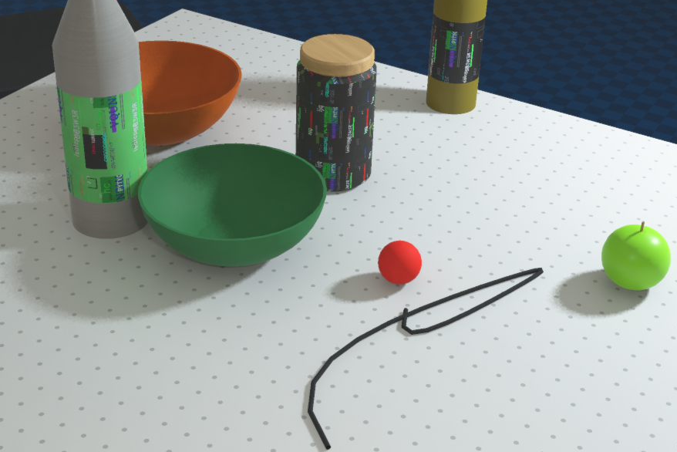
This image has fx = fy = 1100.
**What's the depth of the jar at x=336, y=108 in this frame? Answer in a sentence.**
Measured from the camera, the jar at x=336, y=108 is 108 centimeters away.

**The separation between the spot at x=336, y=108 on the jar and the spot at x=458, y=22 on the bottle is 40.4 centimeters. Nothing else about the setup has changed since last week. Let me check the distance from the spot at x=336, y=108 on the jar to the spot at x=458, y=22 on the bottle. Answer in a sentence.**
The distance from the spot at x=336, y=108 on the jar to the spot at x=458, y=22 on the bottle is 40.4 centimeters.

